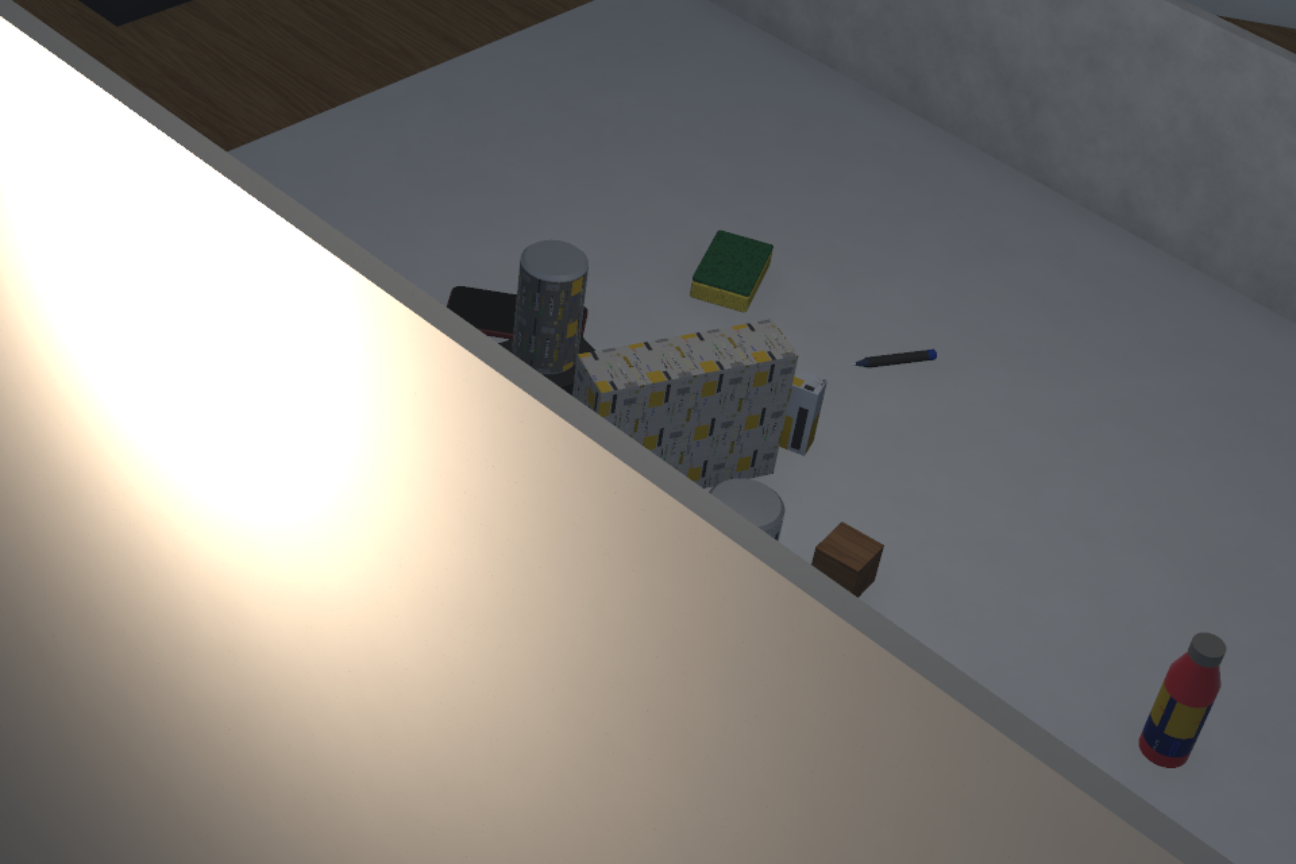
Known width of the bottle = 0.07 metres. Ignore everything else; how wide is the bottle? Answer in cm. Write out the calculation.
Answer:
True size = 7.0 cm (given)
There's nothing to calculate: the width is 7.0 cm.
